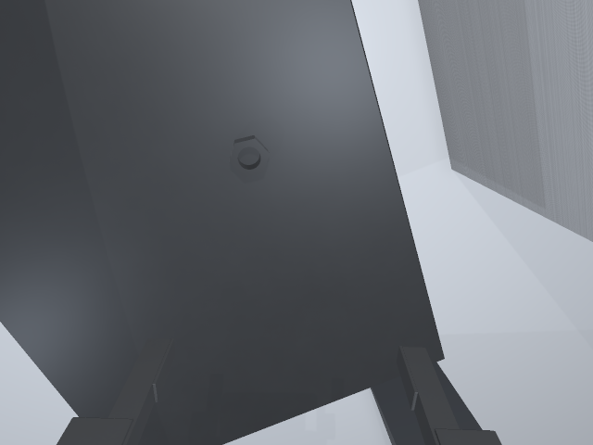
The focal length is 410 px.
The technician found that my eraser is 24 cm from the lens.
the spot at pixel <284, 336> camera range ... 55.9 cm
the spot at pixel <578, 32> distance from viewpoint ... 60.7 cm
